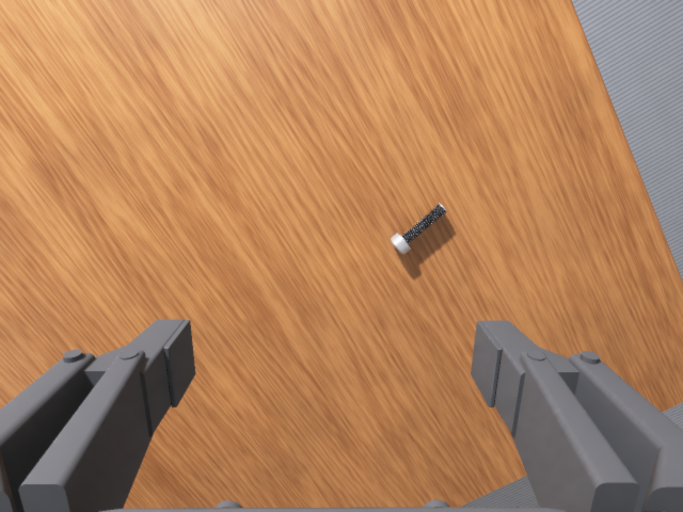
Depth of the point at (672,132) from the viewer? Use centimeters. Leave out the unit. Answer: 120.7
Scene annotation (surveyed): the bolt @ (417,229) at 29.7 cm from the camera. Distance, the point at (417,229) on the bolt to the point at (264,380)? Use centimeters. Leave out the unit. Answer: 17.5
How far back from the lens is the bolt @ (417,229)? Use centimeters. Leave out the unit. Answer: 29.7
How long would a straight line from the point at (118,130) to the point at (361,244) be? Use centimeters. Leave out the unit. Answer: 18.8
